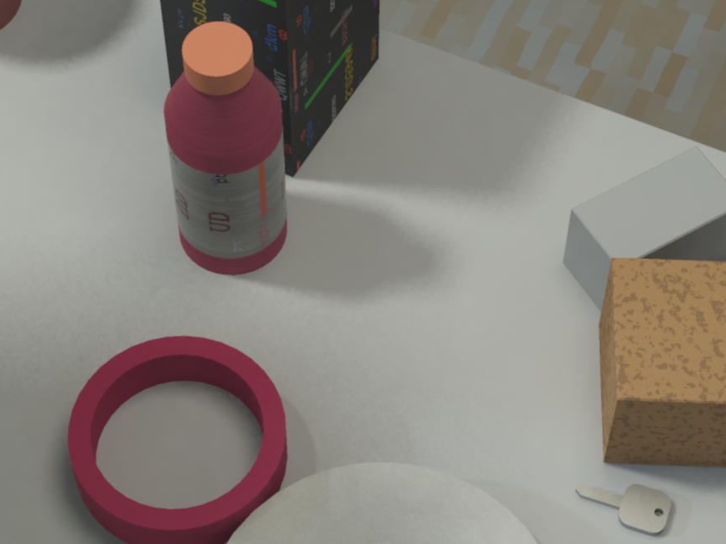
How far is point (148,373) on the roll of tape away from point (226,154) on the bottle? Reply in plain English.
Roughly 111 millimeters in a straight line.

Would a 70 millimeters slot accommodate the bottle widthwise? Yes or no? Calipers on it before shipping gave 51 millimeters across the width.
yes

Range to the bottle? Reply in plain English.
It's 874 millimeters away.

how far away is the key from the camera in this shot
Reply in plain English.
That's 878 millimeters.

